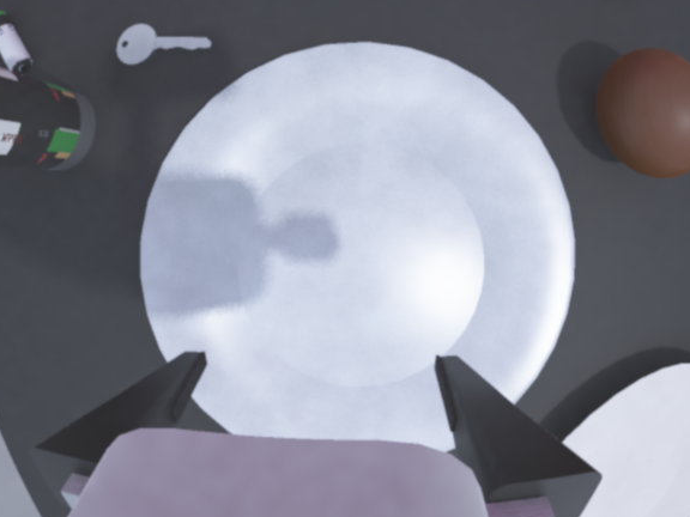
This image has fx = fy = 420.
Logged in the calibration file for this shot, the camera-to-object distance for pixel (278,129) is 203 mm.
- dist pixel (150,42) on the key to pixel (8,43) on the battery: 106 mm
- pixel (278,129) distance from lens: 203 mm
